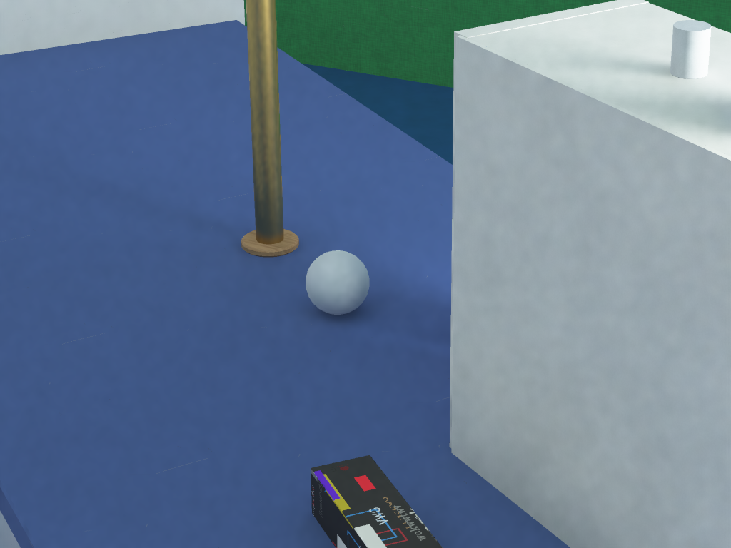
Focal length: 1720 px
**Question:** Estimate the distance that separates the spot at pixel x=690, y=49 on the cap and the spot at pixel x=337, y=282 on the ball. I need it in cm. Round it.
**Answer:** 50

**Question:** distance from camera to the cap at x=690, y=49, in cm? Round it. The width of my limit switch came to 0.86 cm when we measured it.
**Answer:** 107

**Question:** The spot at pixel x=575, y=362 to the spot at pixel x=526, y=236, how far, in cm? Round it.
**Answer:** 9

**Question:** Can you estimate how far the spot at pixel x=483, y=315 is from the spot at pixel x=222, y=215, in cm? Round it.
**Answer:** 56

